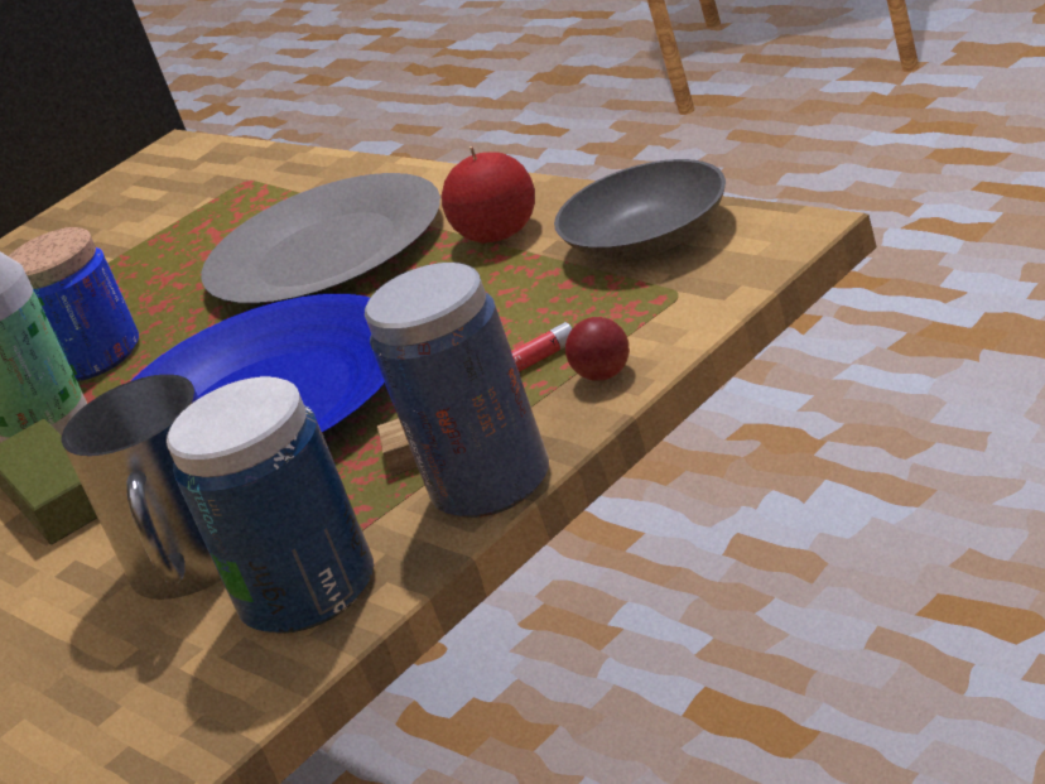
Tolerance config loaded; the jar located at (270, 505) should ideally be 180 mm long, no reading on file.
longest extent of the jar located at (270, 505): 141 mm
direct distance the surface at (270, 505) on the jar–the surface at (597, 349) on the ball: 253 mm
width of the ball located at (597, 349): 39 mm
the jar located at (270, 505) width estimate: 80 mm
